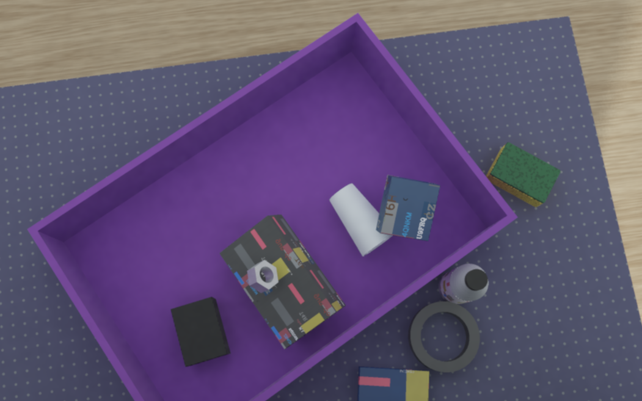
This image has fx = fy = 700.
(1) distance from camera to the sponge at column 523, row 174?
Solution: 114.1 centimetres
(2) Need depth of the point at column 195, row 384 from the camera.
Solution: 109.8 centimetres
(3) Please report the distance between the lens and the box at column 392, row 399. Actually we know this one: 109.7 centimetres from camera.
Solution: 109.7 centimetres
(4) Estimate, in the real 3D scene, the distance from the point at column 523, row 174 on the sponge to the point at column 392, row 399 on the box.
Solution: 41.7 centimetres
